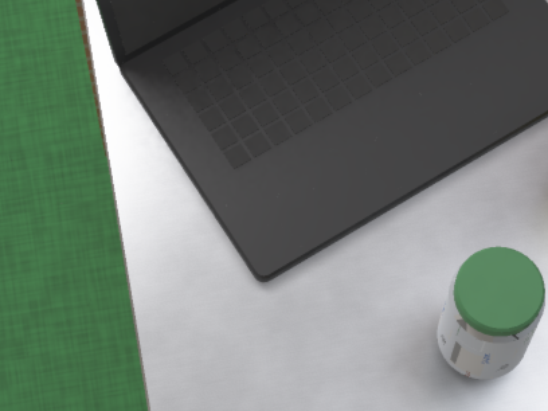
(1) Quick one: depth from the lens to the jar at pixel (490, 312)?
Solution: Approx. 1.36 meters
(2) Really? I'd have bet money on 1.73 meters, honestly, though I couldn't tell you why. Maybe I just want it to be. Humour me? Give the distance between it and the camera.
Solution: Approx. 1.36 meters
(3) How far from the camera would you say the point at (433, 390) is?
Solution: Approx. 1.46 meters
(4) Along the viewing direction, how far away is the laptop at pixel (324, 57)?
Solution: Approx. 1.55 meters
